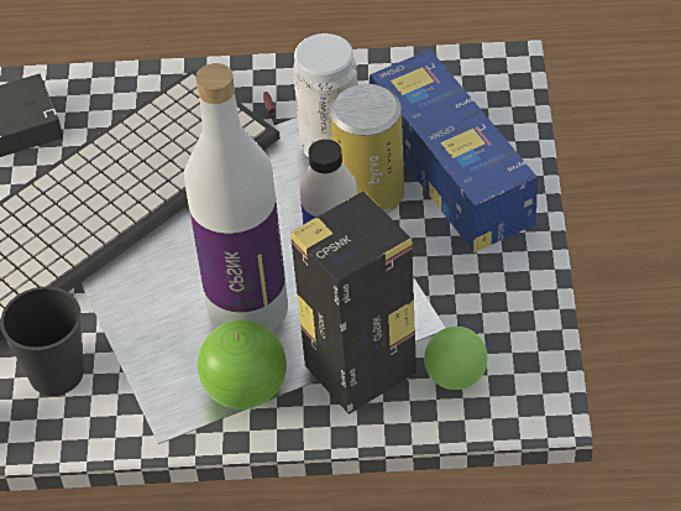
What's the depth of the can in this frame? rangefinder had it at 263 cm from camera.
263 cm
